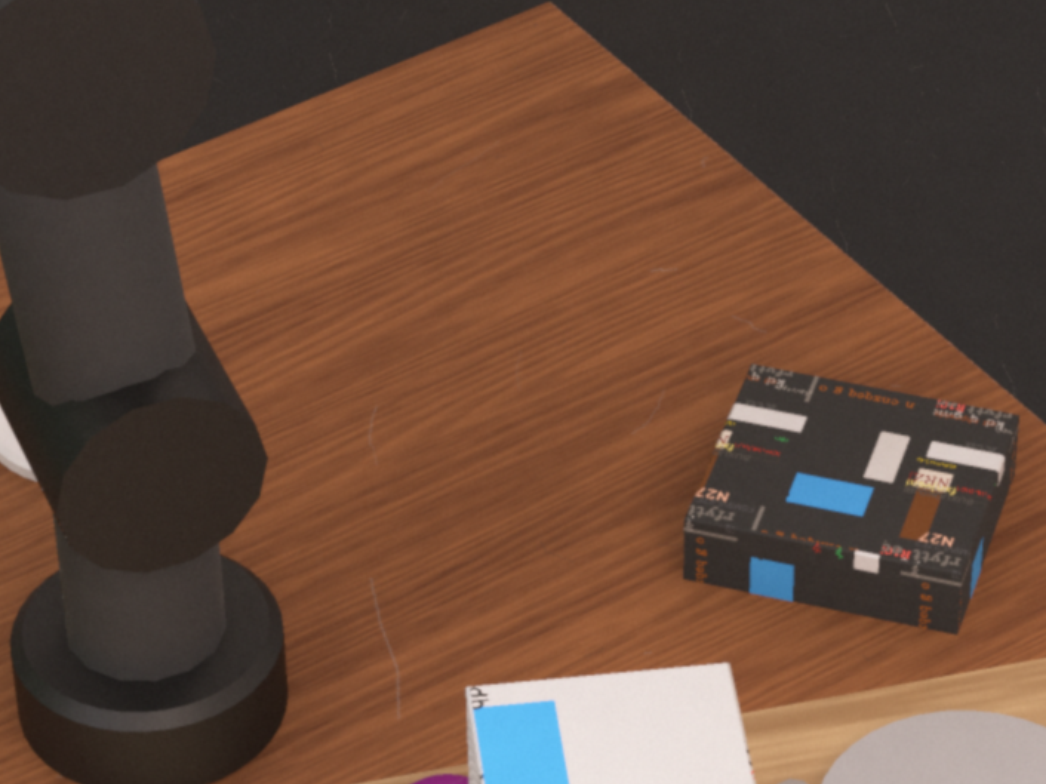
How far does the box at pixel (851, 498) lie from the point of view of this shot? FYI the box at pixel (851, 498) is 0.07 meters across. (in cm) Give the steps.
True span = 7.0 cm, as given
Endpoints: (707, 467), (994, 526)
Span in pixels = √((994 - 707)² + (526 - 467)²) = 293 px
Focal length ≈ 4430 px
Depth = focal length × true span / span in pixels = 4430 × 7.0 / 293 = 105.8 cm
